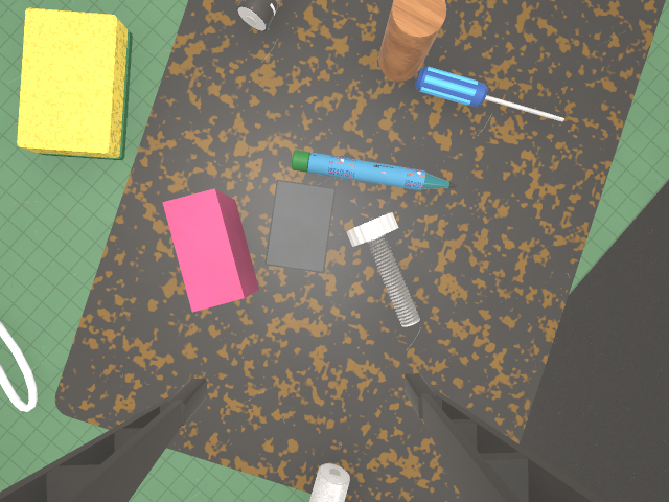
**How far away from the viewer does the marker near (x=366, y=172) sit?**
Measured from the camera, the marker near (x=366, y=172) is 0.283 m away.

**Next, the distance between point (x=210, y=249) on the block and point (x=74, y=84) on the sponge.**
As the crow flies, point (x=210, y=249) on the block to point (x=74, y=84) on the sponge is 0.169 m.

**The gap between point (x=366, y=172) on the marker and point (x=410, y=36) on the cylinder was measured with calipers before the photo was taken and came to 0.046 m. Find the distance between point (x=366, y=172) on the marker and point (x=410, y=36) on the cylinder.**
In the real scene, point (x=366, y=172) on the marker and point (x=410, y=36) on the cylinder are separated by 0.046 m, point to point.

